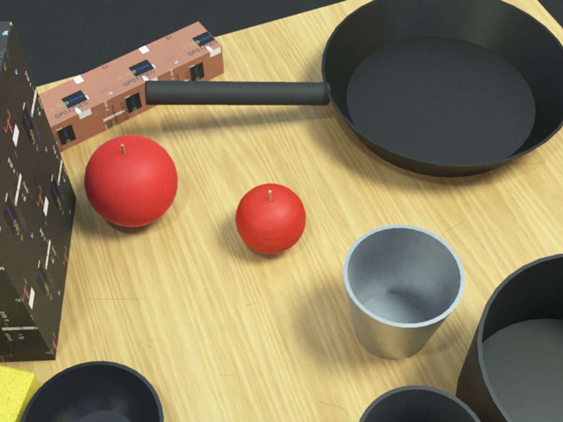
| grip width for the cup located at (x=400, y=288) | 8.7cm. |
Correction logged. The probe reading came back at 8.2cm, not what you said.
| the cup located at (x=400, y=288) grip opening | 8.2cm. |
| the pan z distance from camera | 74.3cm. |
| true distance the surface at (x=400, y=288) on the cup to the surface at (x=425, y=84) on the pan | 23.4cm. |
